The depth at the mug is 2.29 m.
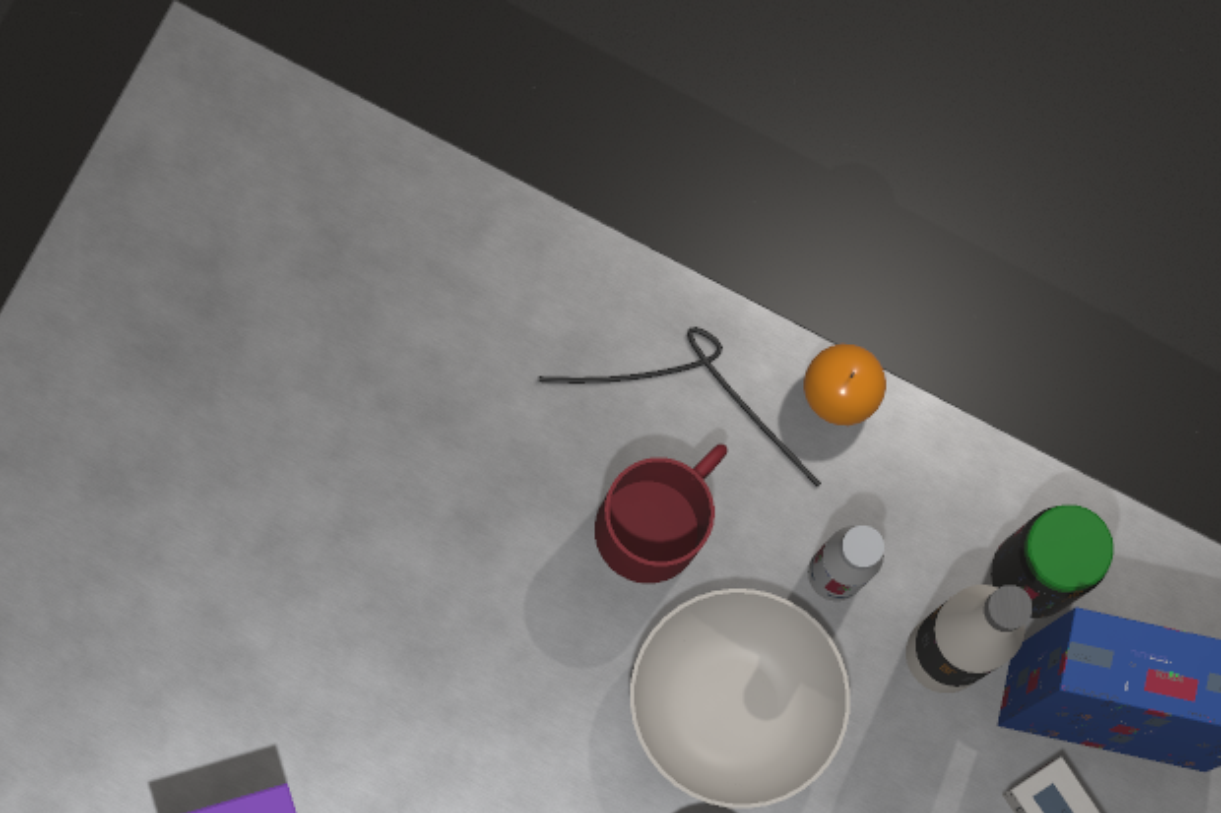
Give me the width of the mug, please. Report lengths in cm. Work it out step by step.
Distance = 229.0 cm (given)
Endpoints: (605, 499), (713, 519)
Apparent size = sqrt((713 - 605)^2 + (519 - 499)^2) = 110 px
Focal length ≈ 3590 px
Real size = distance * apparent size / focal length = 229.0 * 110 / 3590 = 7.0 cm
